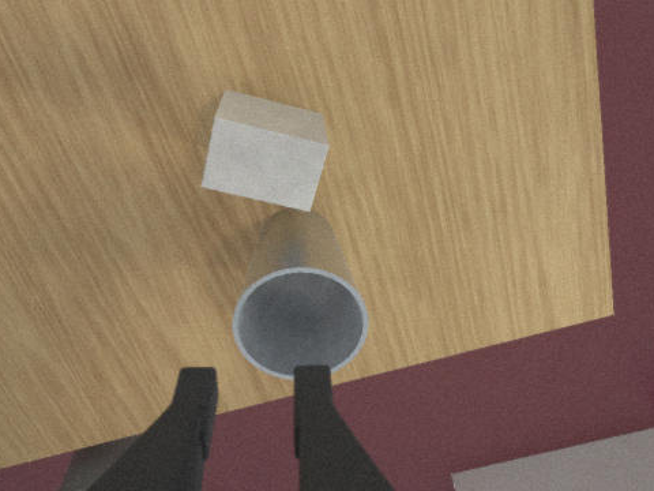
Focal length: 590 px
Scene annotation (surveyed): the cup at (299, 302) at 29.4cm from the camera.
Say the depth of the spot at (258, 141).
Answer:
23.2cm from the camera.
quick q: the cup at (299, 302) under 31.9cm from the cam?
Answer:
yep
